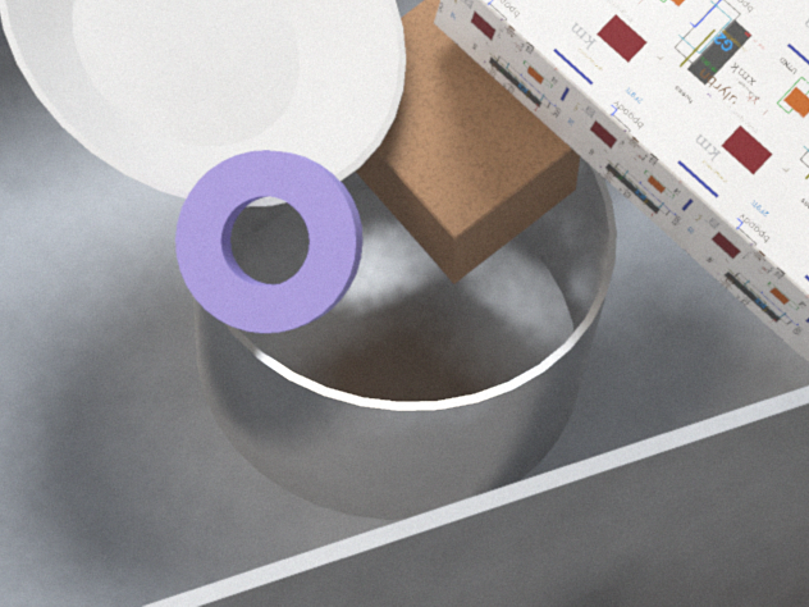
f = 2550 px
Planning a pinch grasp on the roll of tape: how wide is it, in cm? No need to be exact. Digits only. 7
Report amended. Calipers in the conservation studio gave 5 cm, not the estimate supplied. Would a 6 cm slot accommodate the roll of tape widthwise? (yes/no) yes
